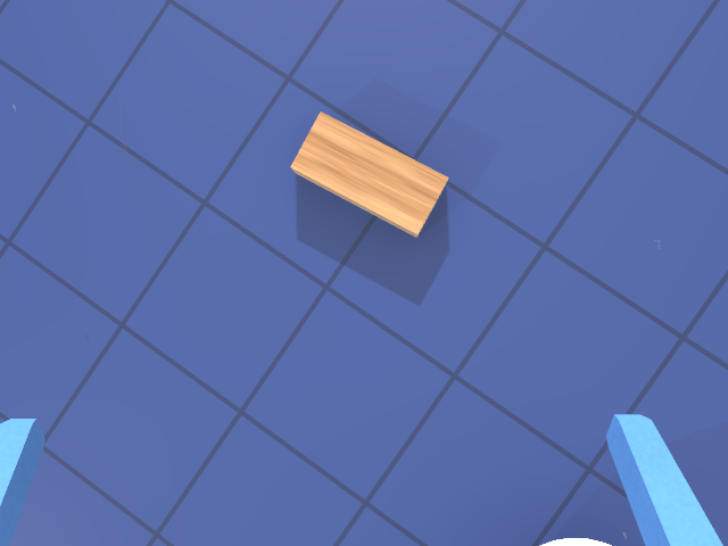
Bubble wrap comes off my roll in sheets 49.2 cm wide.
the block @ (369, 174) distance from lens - 20.3 cm
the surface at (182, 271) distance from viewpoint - 21.6 cm
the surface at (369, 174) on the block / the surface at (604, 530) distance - 12.1 cm
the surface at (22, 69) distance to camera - 22.1 cm
